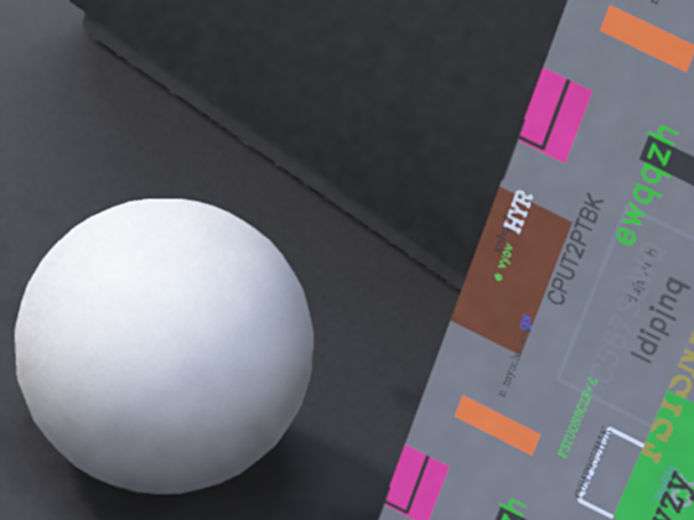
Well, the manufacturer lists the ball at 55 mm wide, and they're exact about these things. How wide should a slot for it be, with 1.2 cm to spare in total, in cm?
6.7
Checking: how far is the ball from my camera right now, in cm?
46.4
